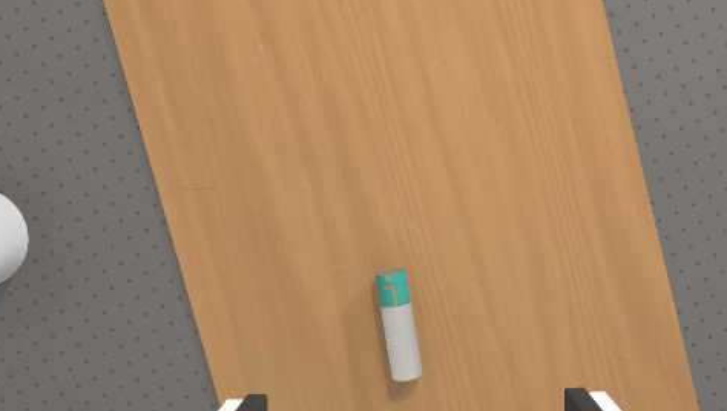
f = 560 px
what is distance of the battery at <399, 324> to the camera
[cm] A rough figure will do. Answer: around 25 centimeters
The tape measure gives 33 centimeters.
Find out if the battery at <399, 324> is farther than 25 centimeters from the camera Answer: yes
